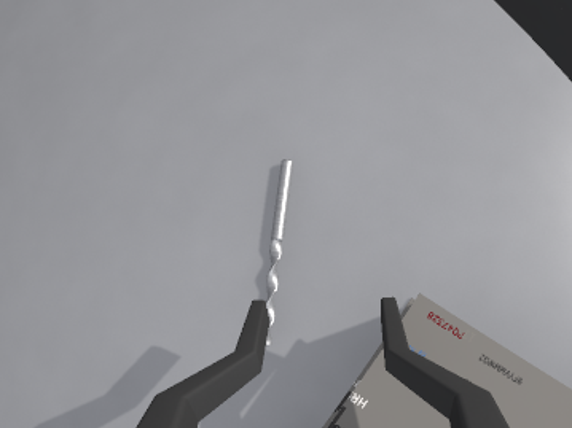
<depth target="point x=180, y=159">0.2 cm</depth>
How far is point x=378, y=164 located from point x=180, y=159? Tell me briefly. Roughly 0.086 m in a straight line.
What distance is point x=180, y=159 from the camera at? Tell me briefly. 0.2 cm can't be right. It looks like about 0.197 m.
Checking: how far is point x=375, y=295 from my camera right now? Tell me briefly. That's 0.168 m.
